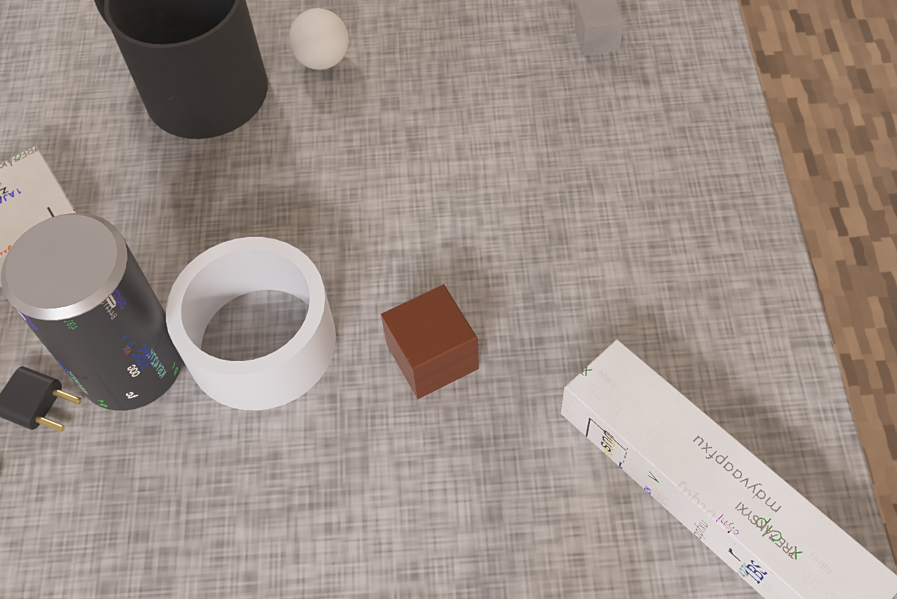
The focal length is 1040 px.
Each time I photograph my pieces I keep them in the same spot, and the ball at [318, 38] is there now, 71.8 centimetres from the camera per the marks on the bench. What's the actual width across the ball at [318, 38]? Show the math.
Distance from the camera ≈ 71.8 cm (as stated)
Endpoints: (289, 38), (347, 38)
Size in pixels = 347 - 289 = 58 px
True size = distance from the camera · size in pixels / focal length = 71.8 · 58 / 1040 = 4.0 cm
